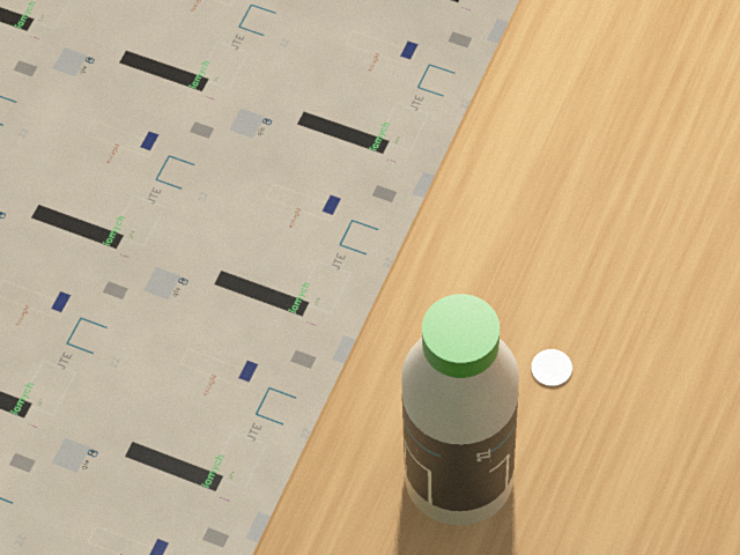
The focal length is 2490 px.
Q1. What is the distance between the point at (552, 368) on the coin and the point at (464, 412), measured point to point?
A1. 12.9cm

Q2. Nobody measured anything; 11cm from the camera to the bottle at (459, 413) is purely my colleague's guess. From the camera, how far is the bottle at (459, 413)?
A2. 97.7cm

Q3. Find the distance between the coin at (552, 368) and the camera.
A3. 109.8cm

